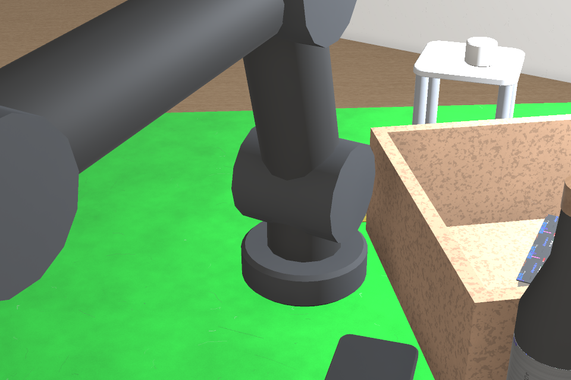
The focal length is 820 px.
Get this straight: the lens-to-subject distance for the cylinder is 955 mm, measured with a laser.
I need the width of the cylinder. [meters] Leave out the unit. 0.035
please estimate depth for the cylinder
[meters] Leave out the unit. 0.955
